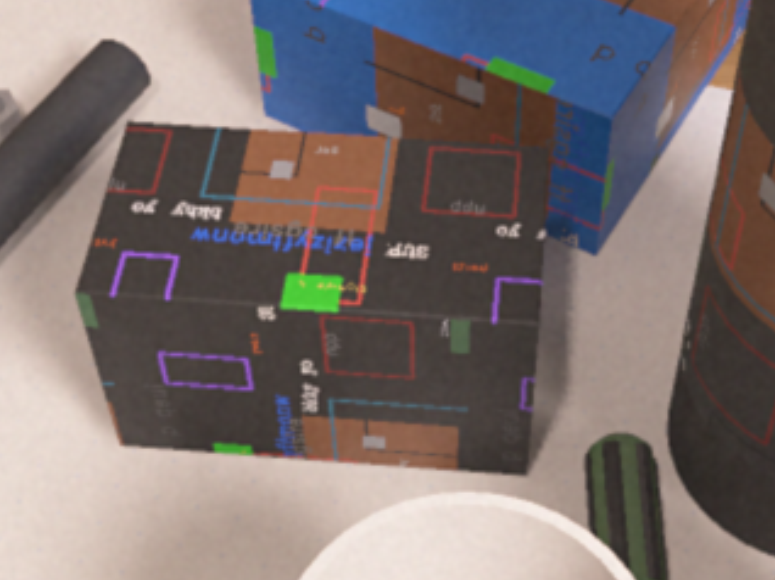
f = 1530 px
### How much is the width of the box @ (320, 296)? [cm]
12.5

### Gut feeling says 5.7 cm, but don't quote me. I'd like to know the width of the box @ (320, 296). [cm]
12.5

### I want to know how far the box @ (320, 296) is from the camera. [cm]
41.4

